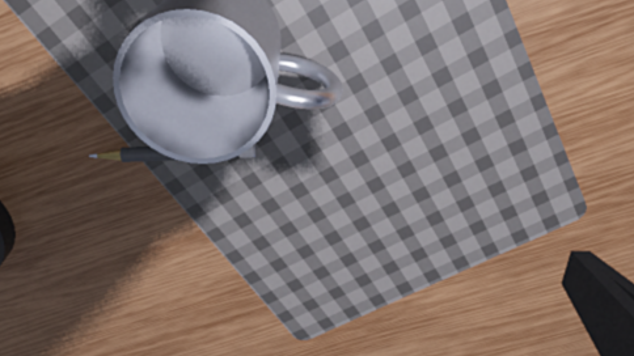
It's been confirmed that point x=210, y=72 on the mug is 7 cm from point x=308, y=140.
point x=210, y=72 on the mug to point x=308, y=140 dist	7 cm
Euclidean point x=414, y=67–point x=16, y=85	22.5 cm
